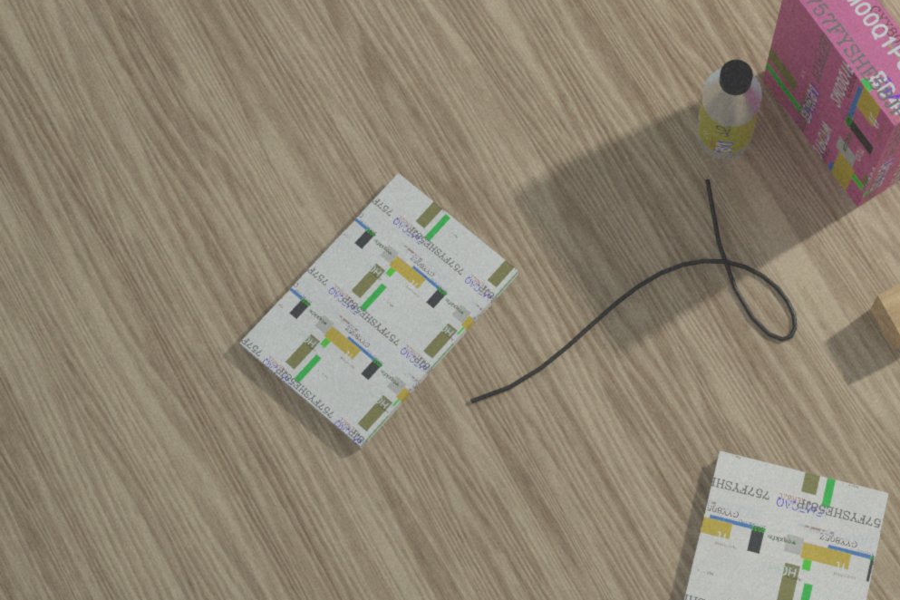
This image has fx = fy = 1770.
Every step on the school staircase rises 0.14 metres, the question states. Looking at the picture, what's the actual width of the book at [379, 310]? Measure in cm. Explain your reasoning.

Distance ≈ 167.9 cm
Endpoints: (321, 256), (439, 361)
Size in the image = √((439 - 321)² + (361 - 256)²) = 158 px
Physical size = distance × size in the image / focal length = 167.9 × 158 / 1770 = 15.0 cm
